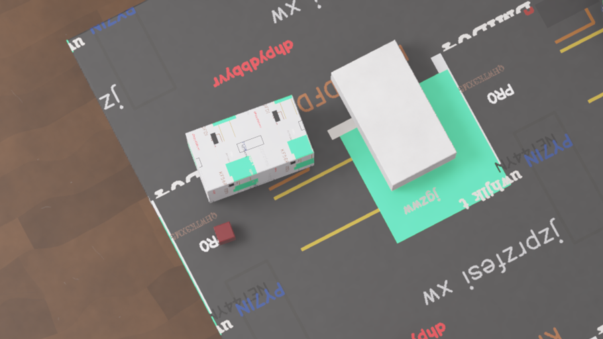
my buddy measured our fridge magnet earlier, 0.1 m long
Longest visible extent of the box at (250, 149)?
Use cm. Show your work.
Depth ≈ 261.3 cm
Opposite edges: (196, 168), (304, 129)
Size in the image = sqrt((304 - 196)^2 + (168 - 129)^2) = 115 px
Focal length ≈ 2340 px
Physical size = depth * size in the image / focal length = 261.3 * 115 / 2340 = 12.8 cm
